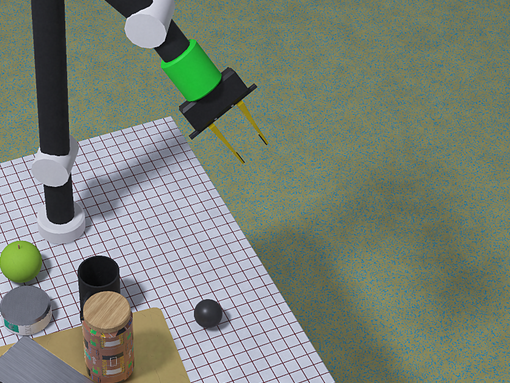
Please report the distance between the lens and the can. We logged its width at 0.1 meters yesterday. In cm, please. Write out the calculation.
Physical size = 10.0 cm, as given
Opposite edges: (1, 314), (51, 306)
Size in the image = √((51 - 1)² + (314 - 306)²) = 51 px
Focal length ≈ 1150 px
Depth = focal length × physical size / size in the image = 1150 × 10.0 / 51 = 225.5 cm
